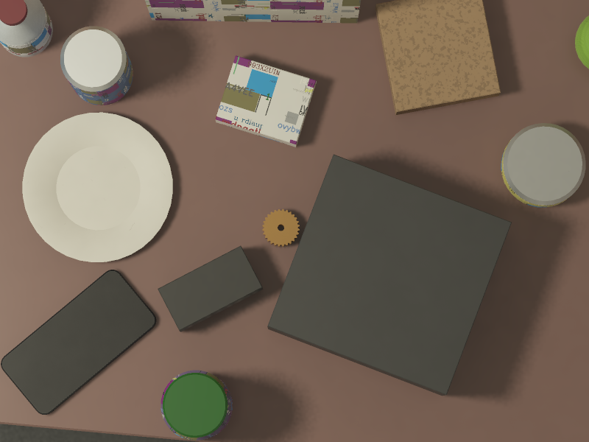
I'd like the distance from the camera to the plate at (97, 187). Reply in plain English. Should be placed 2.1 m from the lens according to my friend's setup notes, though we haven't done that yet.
The depth is 2.71 m.
